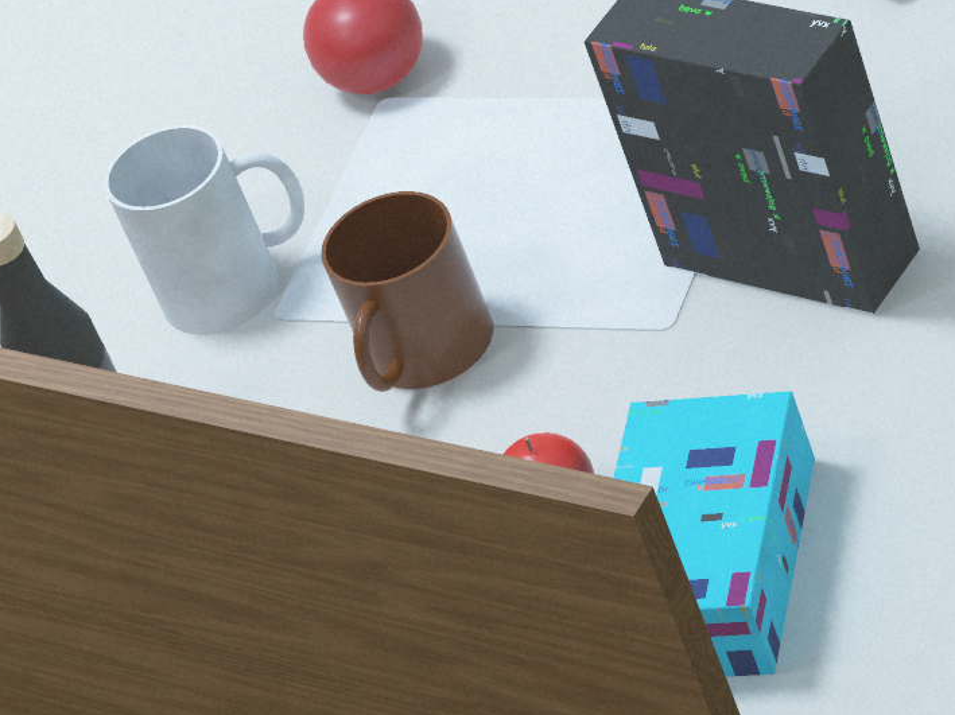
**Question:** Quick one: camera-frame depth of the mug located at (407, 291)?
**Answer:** 2.69 m

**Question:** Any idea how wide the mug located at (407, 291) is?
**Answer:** 0.09 m

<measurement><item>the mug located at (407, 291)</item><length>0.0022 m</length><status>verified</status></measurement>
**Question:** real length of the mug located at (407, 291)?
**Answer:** About 0.13 m, going by the photo. Is 0.0022 m a typo?

